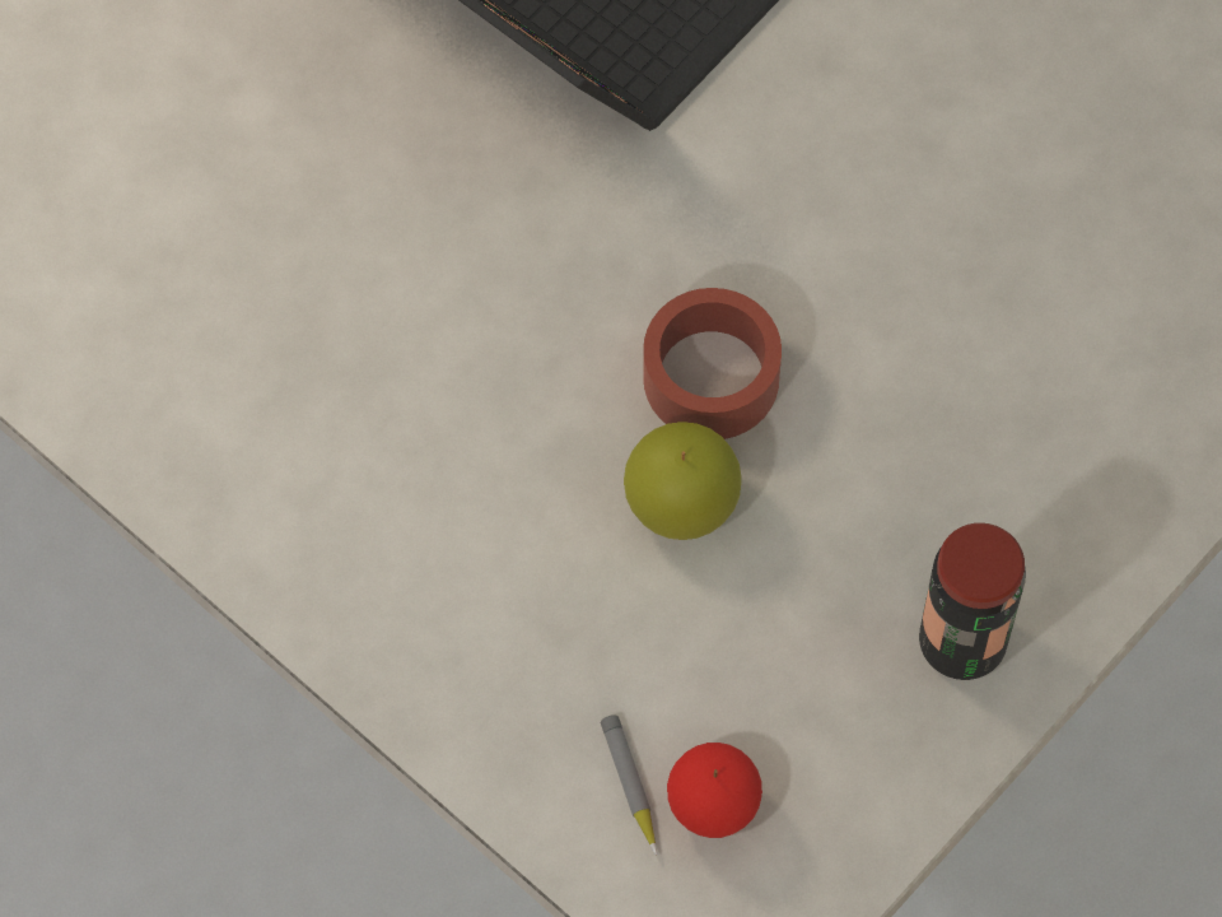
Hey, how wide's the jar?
Around 0.2 feet.
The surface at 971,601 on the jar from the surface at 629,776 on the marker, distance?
Around 0.9 feet.
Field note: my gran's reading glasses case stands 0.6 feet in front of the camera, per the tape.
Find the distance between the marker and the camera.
Around 7.6 feet.
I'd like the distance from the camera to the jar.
Around 7.3 feet.
